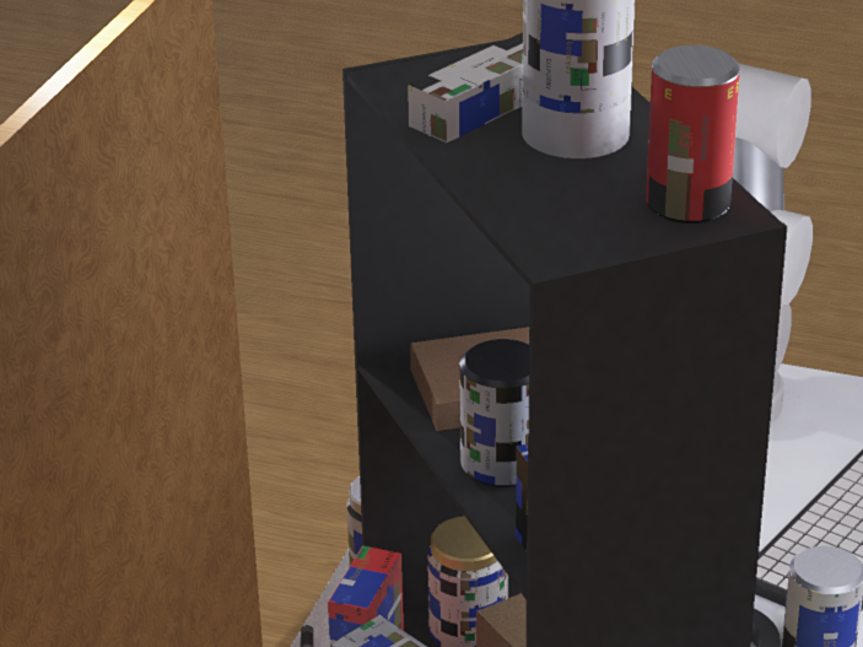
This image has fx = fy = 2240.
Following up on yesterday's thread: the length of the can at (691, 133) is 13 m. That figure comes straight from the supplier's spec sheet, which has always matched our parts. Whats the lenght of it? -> It looks closer to 13 centimetres, so I'd double-check that 13 m.
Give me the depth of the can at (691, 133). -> 167 centimetres
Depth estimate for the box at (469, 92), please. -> 181 centimetres
